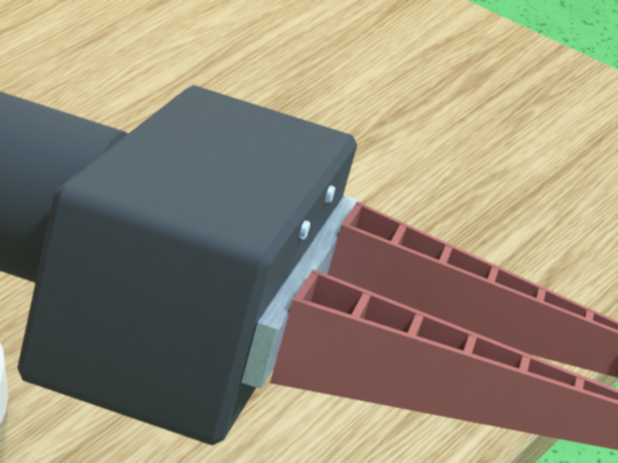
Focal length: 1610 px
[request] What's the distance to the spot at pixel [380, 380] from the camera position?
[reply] The spot at pixel [380, 380] sits about 42.1 cm away.
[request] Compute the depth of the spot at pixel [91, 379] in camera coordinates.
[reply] I'd estimate 41.6 cm.
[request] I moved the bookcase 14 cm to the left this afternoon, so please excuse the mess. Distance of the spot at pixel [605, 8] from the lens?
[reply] Roughly 295.6 cm.
